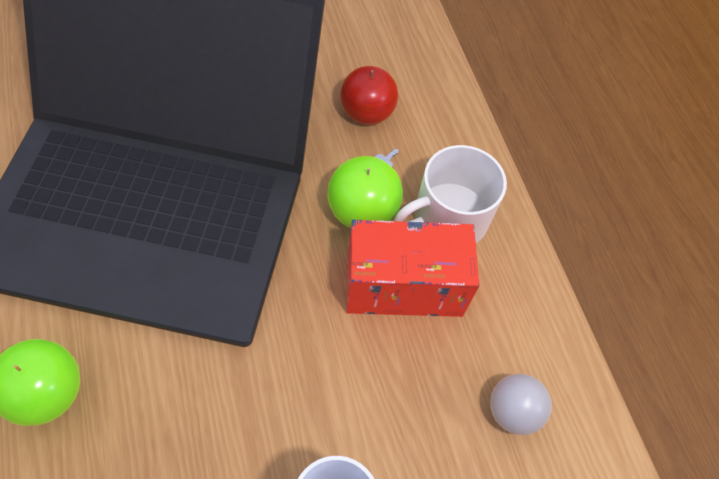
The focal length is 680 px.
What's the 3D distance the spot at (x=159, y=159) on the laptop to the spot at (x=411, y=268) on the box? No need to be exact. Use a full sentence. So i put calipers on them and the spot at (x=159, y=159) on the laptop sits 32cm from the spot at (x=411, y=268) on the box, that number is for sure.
Between the spot at (x=159, y=159) on the laptop and the spot at (x=411, y=268) on the box, the distance is 32cm.
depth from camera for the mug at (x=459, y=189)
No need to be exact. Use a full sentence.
The z-distance from the camera to the mug at (x=459, y=189) is 78cm.
